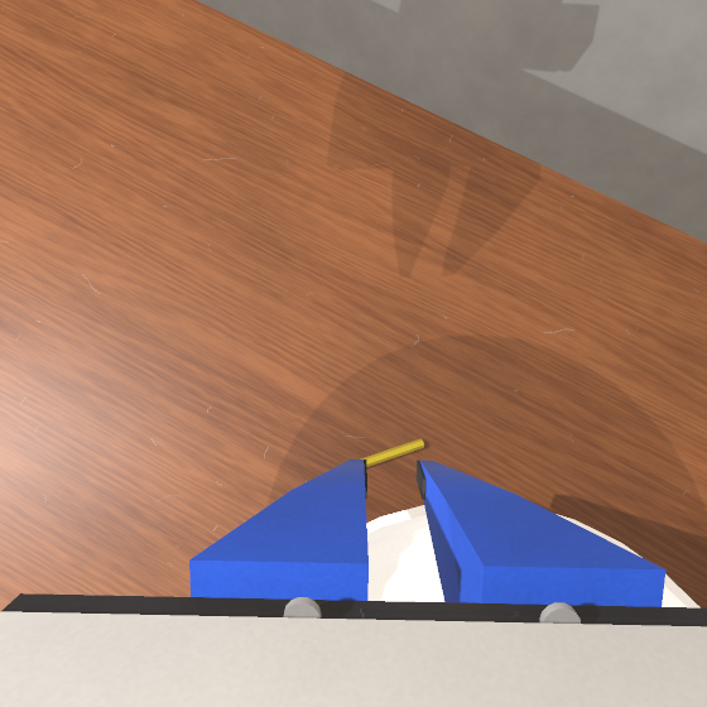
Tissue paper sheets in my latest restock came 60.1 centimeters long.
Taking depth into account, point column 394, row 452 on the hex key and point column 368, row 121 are 17.7 centimeters apart.
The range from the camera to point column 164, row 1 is 27.1 centimeters.
